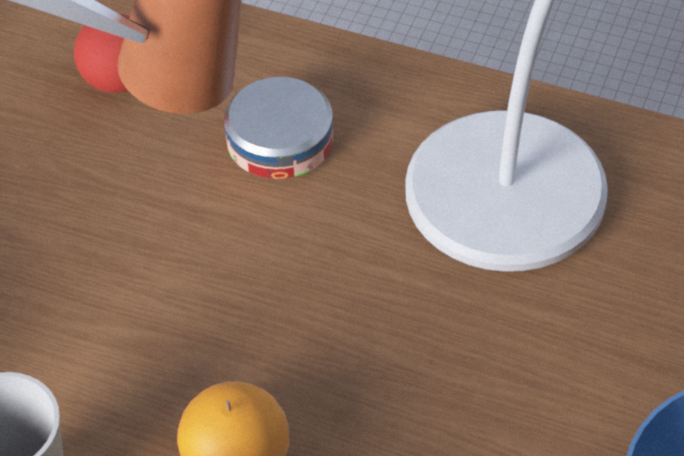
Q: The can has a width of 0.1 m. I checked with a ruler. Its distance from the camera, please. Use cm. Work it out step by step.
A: True size ≈ 10.0 cm (as stated)
Edge pixels: (225, 130), (332, 125)
Size in pixels = sqrt((332 - 225)^2 + (130 - 125)^2) = 107 px
Focal length ≈ 1560 px
Distance = focal length * true size / size in pixels = 1560 * 10.0 / 107 = 145.8 cm
